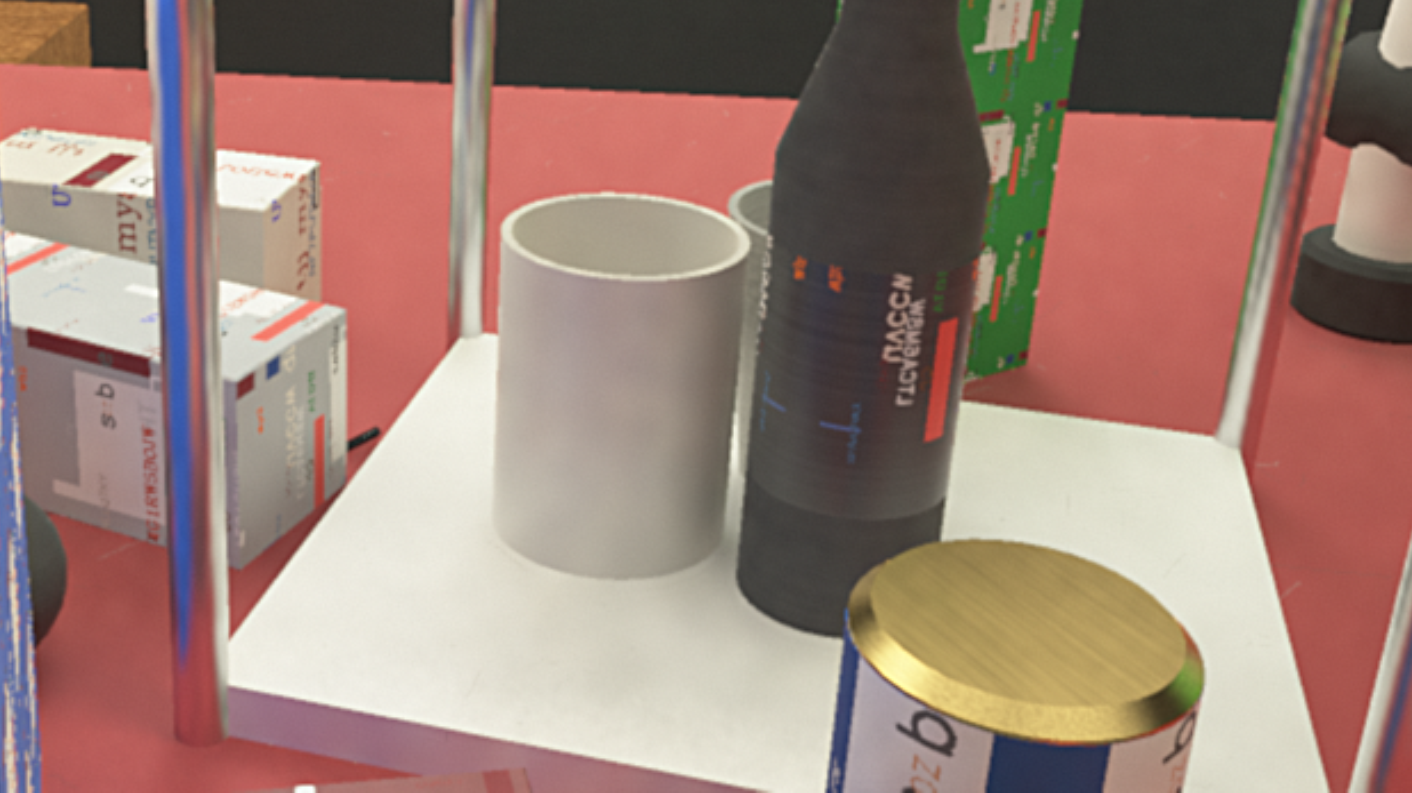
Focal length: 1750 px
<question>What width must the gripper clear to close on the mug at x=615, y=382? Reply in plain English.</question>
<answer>Edge to edge, the mug at x=615, y=382 spans 73 millimeters.</answer>
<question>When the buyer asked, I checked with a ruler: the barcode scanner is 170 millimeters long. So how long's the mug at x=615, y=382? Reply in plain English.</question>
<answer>The overall length of the mug at x=615, y=382 works out to 125 millimeters.</answer>
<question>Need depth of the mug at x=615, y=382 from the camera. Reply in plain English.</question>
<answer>The camera is separated from the mug at x=615, y=382 by 516 millimeters.</answer>
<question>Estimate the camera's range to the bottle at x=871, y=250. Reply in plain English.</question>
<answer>The distance from the camera to the bottle at x=871, y=250 is 471 millimeters.</answer>
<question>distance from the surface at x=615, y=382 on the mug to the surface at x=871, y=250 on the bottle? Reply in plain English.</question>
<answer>A string stretched from the surface at x=615, y=382 on the mug to the surface at x=871, y=250 on the bottle would measure 89 millimeters.</answer>
